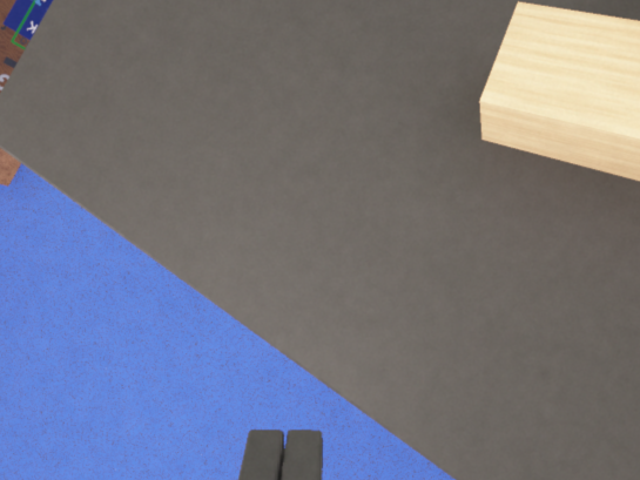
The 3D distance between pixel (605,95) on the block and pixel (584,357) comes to 4 inches.
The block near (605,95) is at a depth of 6.5 inches.
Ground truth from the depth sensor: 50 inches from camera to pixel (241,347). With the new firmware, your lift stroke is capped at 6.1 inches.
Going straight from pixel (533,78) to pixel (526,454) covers 5.8 inches.
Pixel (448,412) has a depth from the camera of 8 inches.
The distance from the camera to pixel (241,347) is 50 inches.
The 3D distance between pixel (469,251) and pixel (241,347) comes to 44.5 inches.
